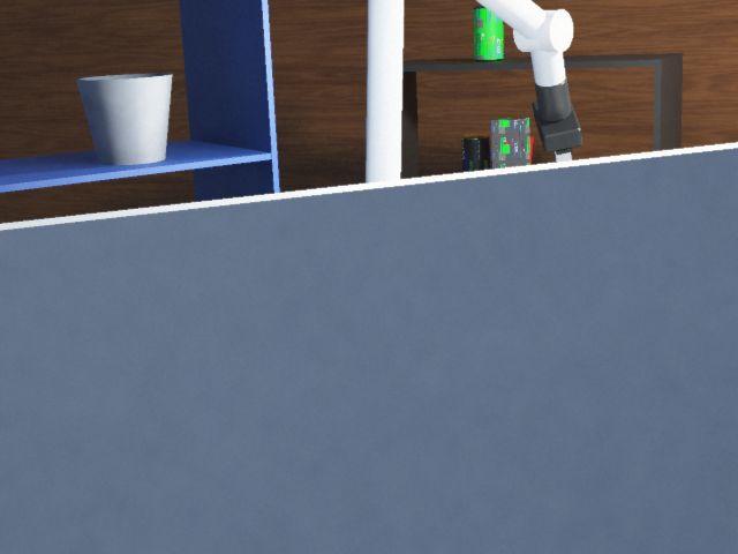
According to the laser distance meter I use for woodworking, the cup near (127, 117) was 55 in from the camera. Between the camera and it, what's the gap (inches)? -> 55 in
